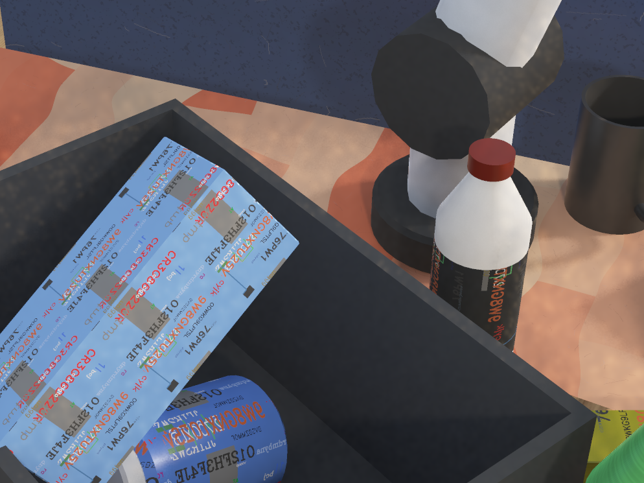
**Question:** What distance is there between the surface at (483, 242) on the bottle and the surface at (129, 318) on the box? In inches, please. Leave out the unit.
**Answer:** 10.9

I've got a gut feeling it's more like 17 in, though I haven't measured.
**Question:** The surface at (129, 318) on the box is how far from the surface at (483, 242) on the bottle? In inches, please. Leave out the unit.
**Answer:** 10.9

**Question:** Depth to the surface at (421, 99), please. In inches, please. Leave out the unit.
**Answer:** 39.7

